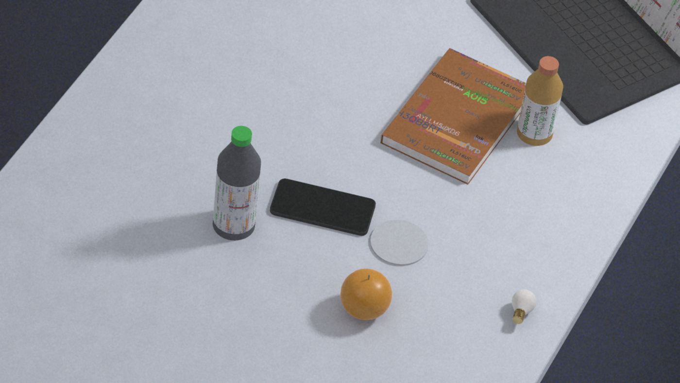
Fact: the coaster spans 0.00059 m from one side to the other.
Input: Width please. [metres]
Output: 0.00059 m can't be right. It looks like about 0.09 m.
